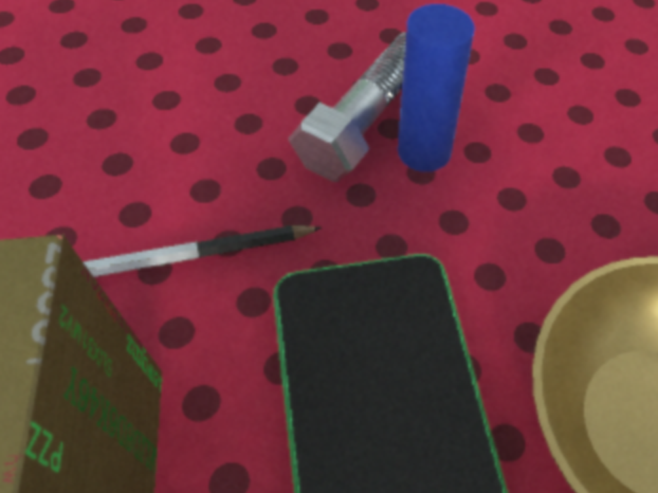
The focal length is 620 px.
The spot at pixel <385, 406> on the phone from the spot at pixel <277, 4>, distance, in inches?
around 10.2 inches
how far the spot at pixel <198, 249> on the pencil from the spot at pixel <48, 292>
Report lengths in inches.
around 4.6 inches
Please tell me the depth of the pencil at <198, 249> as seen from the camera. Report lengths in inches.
around 10.9 inches
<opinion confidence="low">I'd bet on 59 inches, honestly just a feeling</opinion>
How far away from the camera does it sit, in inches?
around 10.9 inches
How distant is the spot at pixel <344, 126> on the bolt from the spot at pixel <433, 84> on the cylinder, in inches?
around 1.8 inches
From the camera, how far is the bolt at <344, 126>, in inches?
around 11.1 inches
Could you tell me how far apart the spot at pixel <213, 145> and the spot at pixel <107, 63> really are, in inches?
around 3.4 inches
